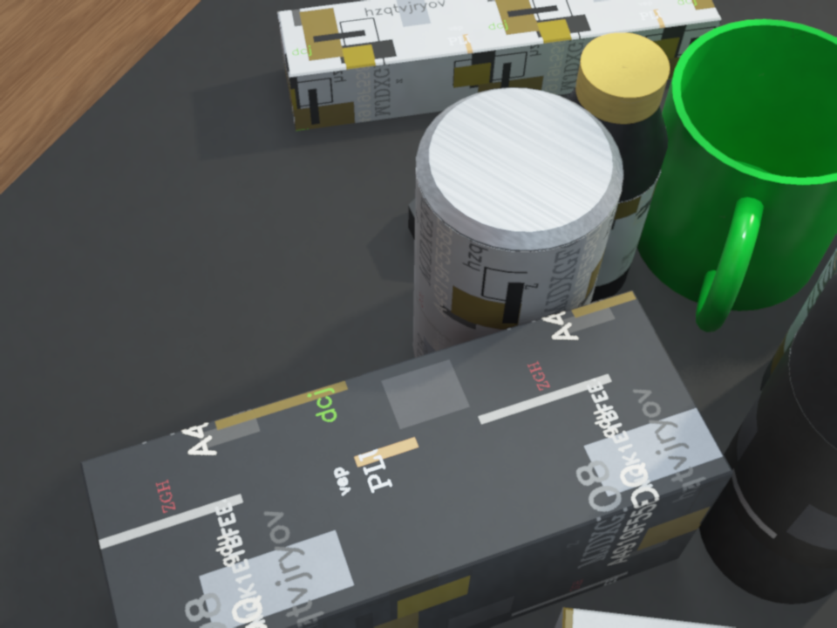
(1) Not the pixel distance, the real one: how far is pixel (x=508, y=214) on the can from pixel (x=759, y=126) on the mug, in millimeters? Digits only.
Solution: 194
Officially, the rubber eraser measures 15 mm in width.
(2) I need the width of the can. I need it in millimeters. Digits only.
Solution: 63
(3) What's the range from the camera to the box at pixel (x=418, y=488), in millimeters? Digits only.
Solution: 332
